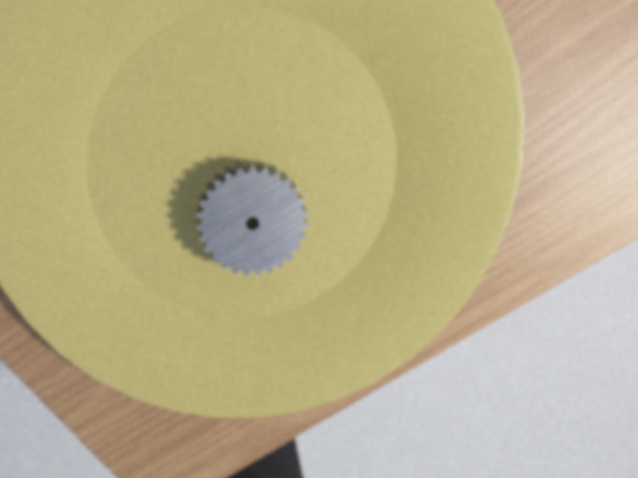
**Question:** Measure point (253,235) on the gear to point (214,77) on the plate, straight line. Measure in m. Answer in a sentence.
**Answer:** The segment joining point (253,235) on the gear and point (214,77) on the plate has a length of 0.076 metres.

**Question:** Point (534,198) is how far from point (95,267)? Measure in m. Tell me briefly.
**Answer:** The distance from point (95,267) to point (534,198) is 0.229 metres.

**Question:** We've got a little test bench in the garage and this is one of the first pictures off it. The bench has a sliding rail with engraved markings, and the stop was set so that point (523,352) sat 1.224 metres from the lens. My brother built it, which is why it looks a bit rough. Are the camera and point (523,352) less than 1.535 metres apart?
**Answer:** Yes

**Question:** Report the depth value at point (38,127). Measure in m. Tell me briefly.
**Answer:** Point (38,127) is at a depth of 0.277 metres.

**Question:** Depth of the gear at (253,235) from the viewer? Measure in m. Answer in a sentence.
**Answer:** The range from the camera to the gear at (253,235) is 0.299 metres.

